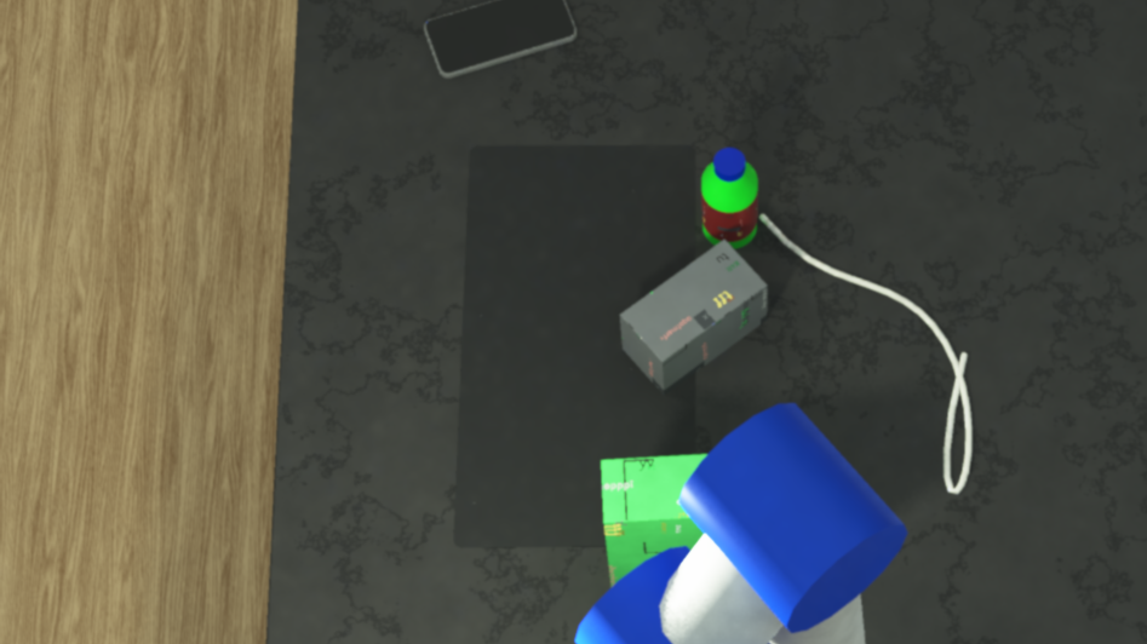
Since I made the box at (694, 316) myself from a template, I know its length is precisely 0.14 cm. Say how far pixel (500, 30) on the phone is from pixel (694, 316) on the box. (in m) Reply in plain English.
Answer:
They're about 0.42 m apart.
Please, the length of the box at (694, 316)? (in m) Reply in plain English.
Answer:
Roughly 0.14 m. The 0.14 cm figure must have the wrong number or unit.
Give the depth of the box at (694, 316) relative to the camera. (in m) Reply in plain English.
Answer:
About 2.65 m from the camera.
